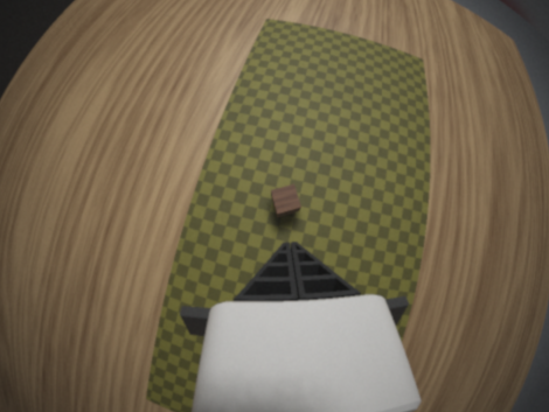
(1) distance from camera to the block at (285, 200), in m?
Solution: 0.194m.
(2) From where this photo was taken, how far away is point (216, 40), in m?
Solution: 0.258m.
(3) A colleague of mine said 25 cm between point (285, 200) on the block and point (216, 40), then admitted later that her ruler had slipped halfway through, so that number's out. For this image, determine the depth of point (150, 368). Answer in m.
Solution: 0.184m.
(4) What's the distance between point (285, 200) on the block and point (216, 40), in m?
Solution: 0.231m.
